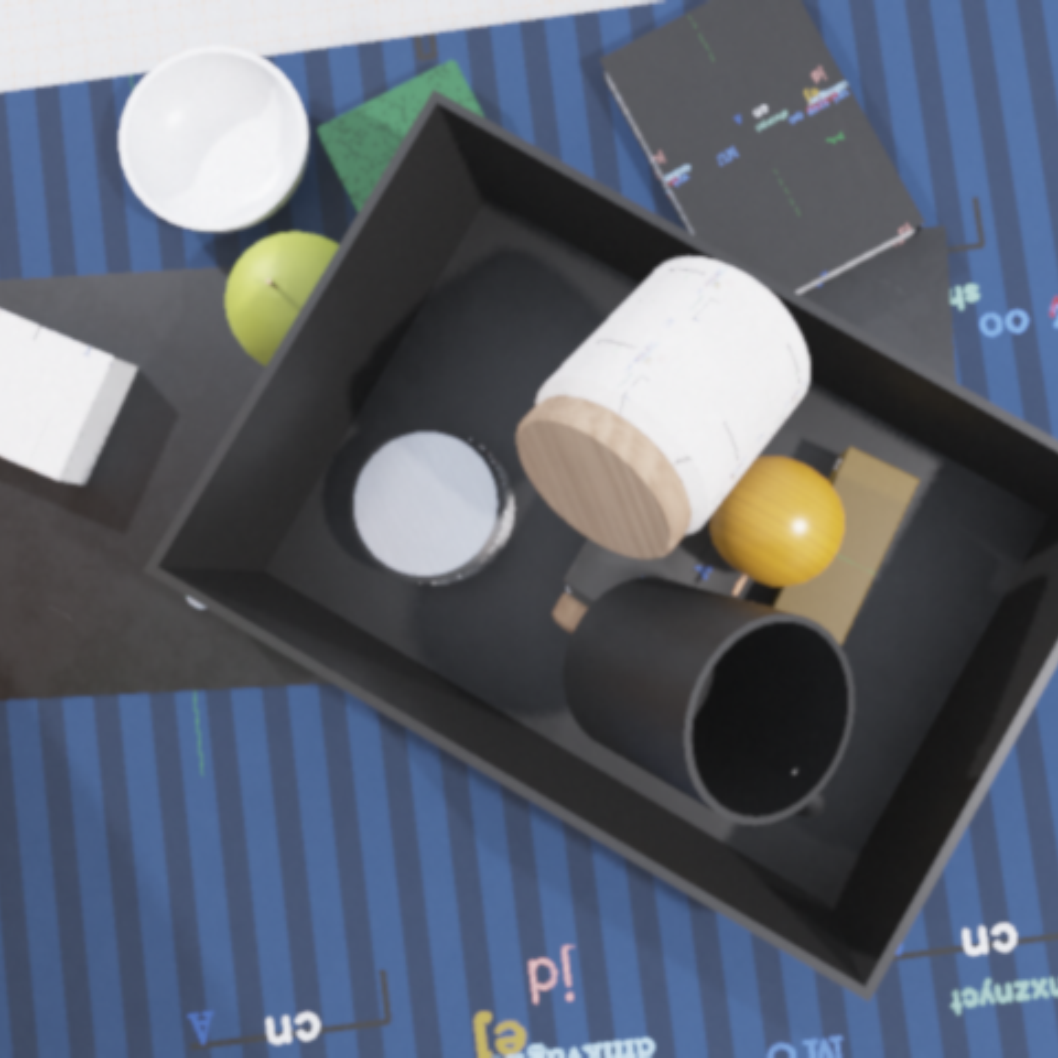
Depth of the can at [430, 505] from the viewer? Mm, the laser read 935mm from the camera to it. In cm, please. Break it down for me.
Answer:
Depth ≈ 93.5 cm (as stated)
No estimate is needed, so the answer is 93.5 cm.
